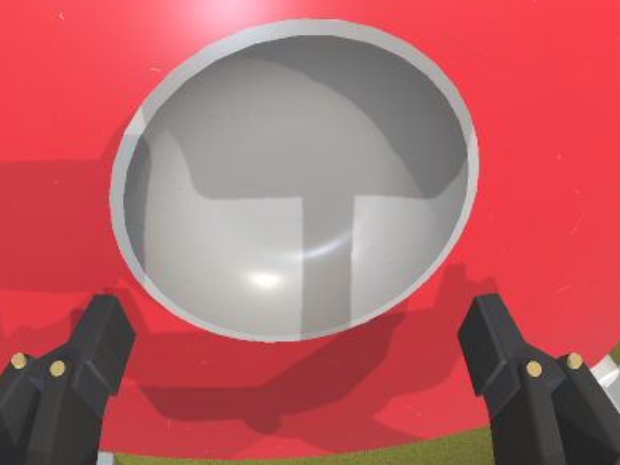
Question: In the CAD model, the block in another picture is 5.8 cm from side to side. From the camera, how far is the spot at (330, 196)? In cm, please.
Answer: roughly 10.3cm

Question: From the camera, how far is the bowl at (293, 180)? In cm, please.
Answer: roughly 9.8cm

